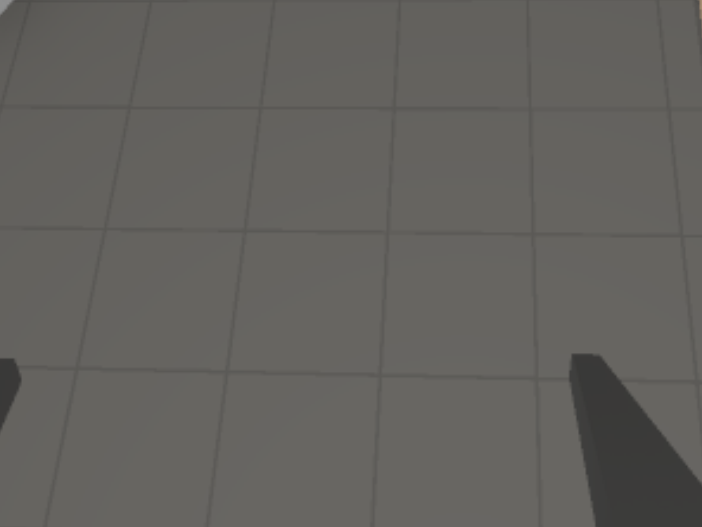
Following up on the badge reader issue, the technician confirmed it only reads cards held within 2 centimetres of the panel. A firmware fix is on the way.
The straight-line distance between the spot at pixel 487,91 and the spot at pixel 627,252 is 5.1 centimetres.
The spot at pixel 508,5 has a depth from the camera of 21.8 centimetres.
